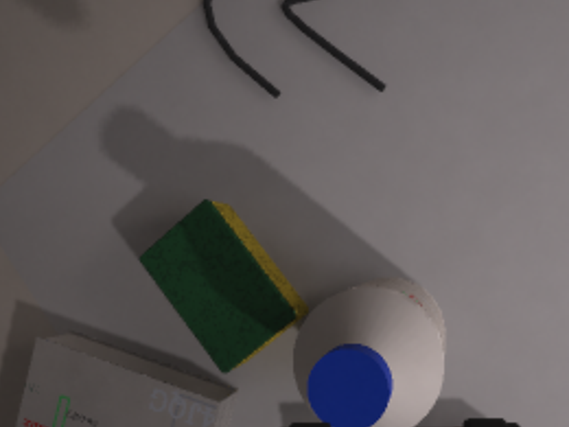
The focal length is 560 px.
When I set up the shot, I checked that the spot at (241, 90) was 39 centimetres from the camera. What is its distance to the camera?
39 centimetres
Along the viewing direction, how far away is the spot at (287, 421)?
approximately 36.6 centimetres
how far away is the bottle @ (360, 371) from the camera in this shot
approximately 19.7 centimetres
